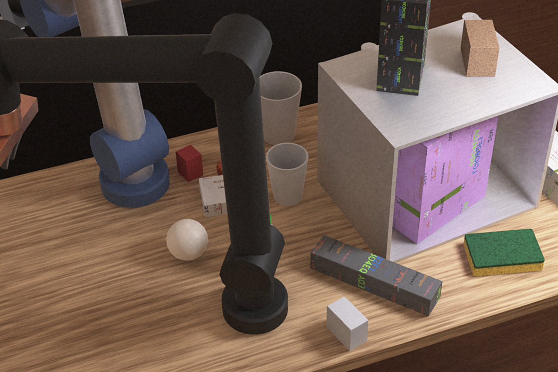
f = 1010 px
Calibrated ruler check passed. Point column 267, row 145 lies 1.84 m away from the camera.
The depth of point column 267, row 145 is 1.84 m.
